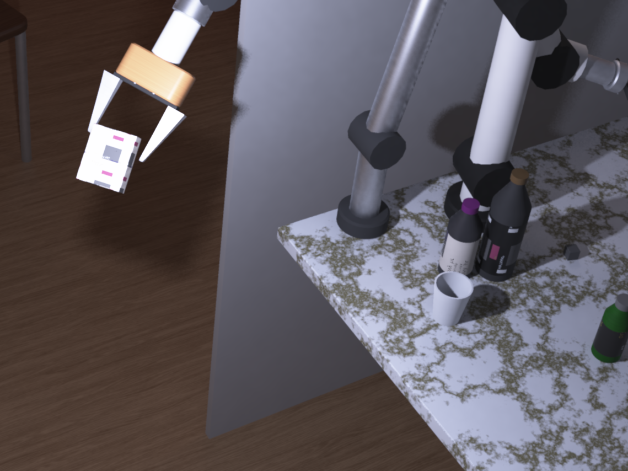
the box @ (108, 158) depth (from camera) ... 197cm
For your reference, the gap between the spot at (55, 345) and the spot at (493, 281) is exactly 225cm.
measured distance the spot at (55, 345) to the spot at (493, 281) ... 225cm
